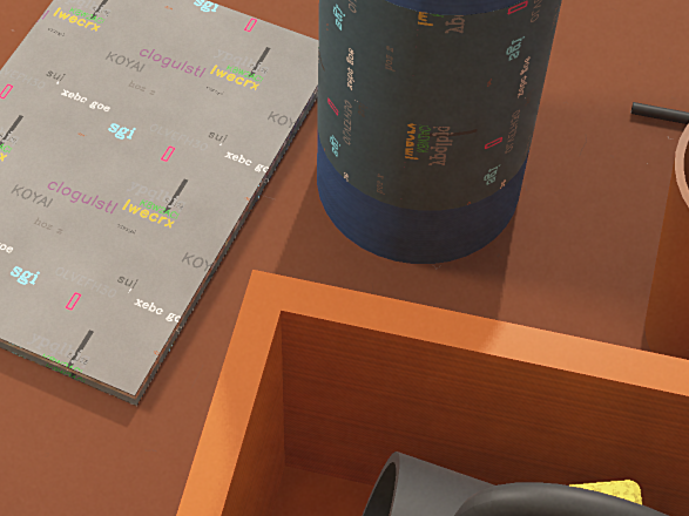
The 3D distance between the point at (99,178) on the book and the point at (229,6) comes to 118 mm.
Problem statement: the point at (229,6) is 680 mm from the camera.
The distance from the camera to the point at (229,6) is 680 mm.
